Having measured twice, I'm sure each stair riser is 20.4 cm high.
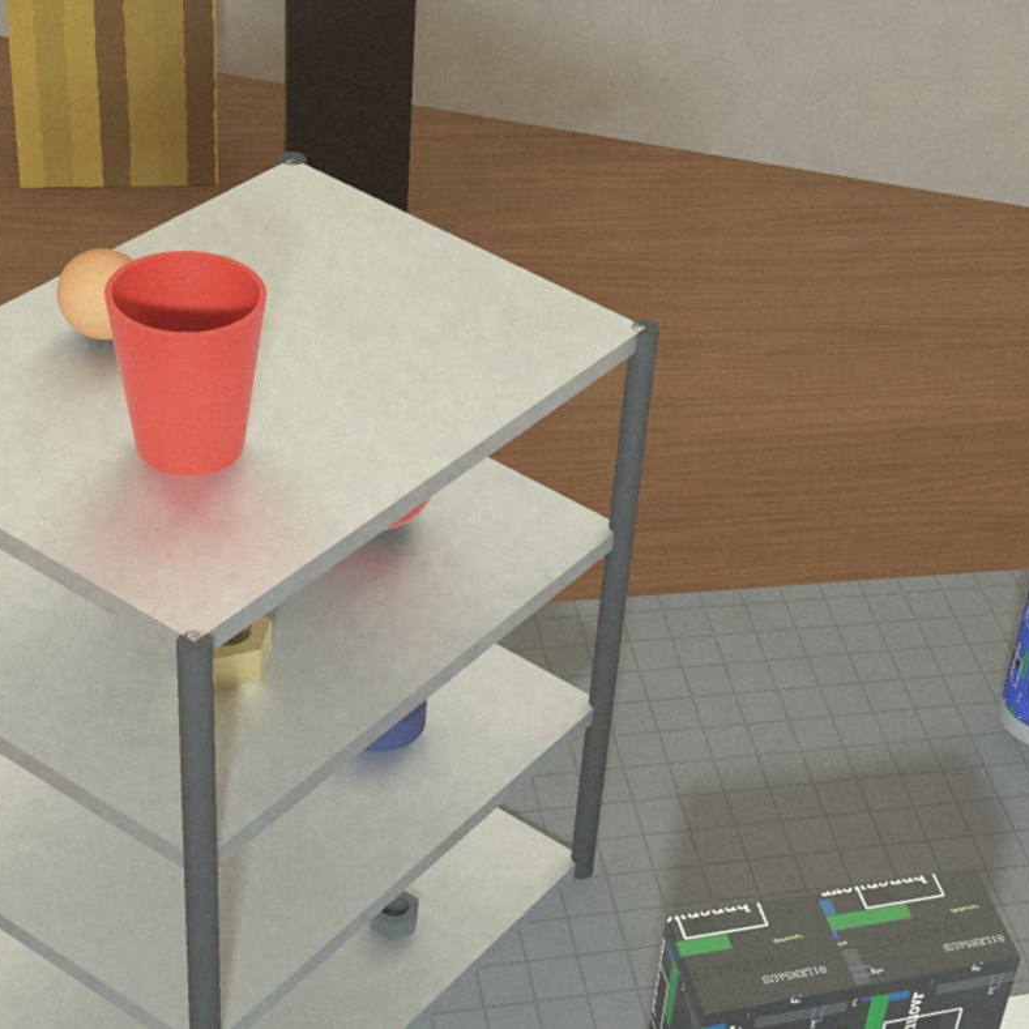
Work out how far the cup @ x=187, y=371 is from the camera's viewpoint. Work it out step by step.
Actual size ≈ 9.8 cm
Endpoints: (177, 251), (220, 469)
Apparent size = √((220 - 177)² + (469 - 251)²) = 222 px
Focal length ≈ 2280 px
Depth = focal length × actual size / apparent size = 2280 × 9.8 / 222 = 100.6 cm
